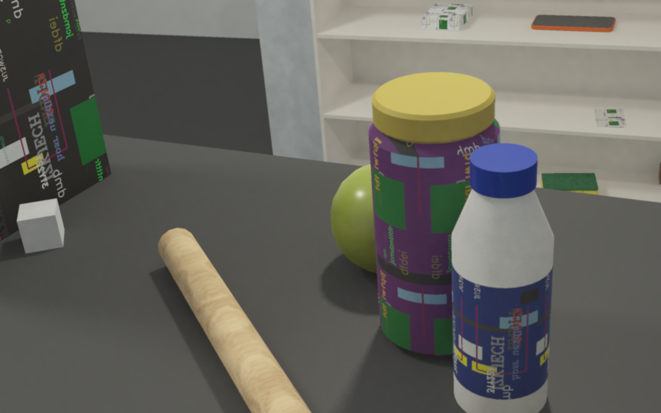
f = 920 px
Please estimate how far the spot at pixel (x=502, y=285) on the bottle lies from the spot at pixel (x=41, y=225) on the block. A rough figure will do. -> 35 centimetres.
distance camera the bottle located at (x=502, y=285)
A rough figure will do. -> 42 centimetres.
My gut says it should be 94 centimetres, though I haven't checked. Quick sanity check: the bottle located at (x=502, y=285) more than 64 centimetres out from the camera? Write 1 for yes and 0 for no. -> 0
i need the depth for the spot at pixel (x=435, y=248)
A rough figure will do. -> 47 centimetres.
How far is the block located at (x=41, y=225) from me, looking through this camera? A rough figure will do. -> 63 centimetres.
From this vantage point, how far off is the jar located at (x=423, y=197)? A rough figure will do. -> 45 centimetres.
